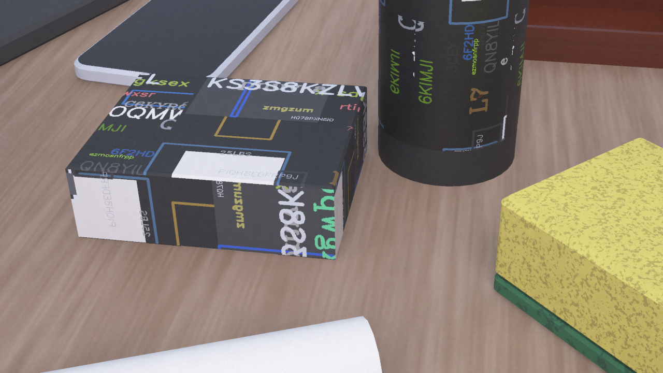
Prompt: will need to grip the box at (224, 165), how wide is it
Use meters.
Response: My estimate is 0.1 m.

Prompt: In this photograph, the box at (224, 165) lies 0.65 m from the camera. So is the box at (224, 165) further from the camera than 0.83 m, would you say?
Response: no

